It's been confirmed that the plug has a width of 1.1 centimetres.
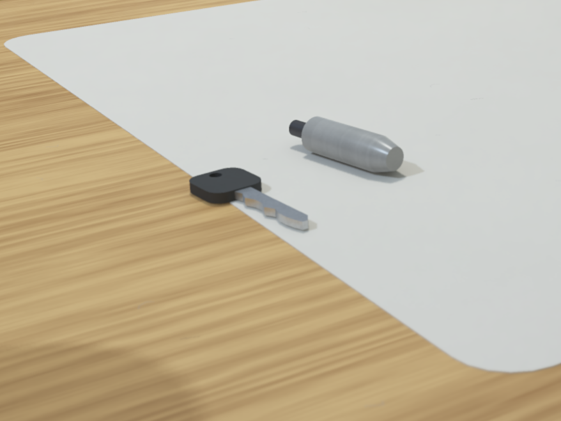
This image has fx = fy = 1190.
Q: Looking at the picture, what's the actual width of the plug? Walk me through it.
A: True size = 1.1 cm (as stated)
Answer: 1.1 cm
